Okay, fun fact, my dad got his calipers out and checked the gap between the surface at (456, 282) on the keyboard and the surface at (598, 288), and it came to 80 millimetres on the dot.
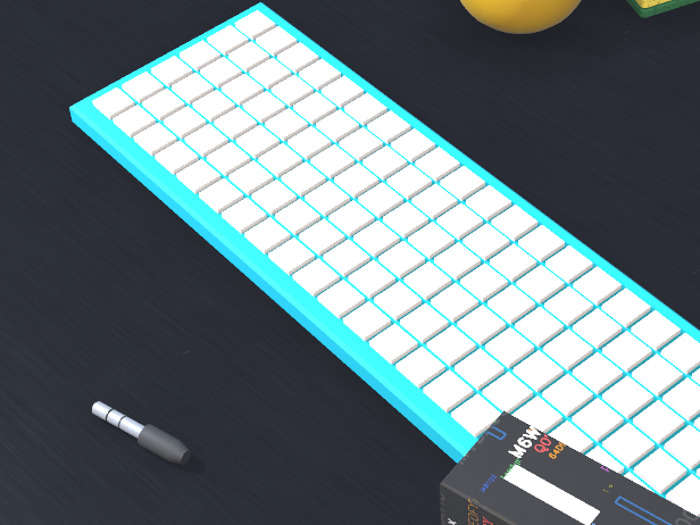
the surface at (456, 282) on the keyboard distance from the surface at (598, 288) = 80 millimetres.
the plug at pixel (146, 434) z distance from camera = 949 millimetres.
